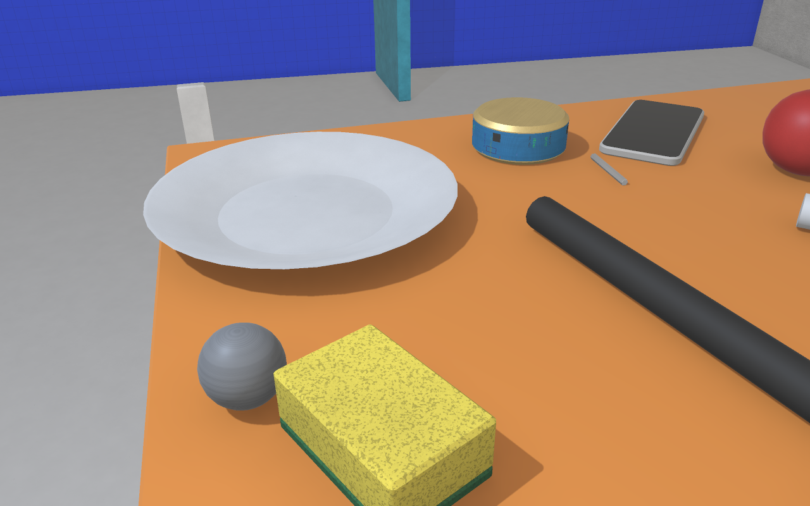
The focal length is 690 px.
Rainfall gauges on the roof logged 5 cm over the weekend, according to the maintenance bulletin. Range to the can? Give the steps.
Actual span ≈ 8.2 cm
Edges: (472, 127), (567, 134)
Span in the image = √((567 - 472)² + (134 - 127)²) = 95 px
Depth = focal length · actual span / span in the image = 690 · 8.2 / 95 = 59.6 cm
